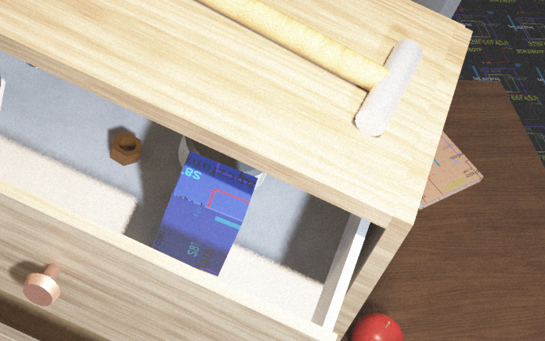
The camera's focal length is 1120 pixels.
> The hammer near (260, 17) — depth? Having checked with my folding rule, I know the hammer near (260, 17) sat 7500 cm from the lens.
Roughly 96.6 cm. The 7500 cm figure must have the wrong number or unit.
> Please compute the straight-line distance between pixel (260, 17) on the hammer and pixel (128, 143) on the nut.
17.3 cm
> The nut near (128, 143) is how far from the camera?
102.8 cm
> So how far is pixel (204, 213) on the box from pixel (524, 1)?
269.2 cm
